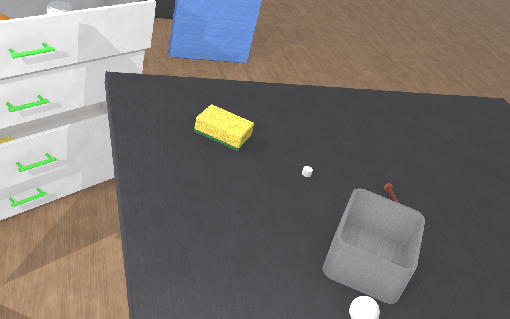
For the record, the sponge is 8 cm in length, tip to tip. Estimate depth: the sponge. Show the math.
Actual span = 8.0 cm (your figure)
Edges: (197, 116), (249, 138)
Apparent span = √((249 - 197)² + (138 - 116)²) = 56 px
Focal length ≈ 560 px
Depth = focal length × actual span / apparent span = 560 × 8.0 / 56 = 80.0 cm
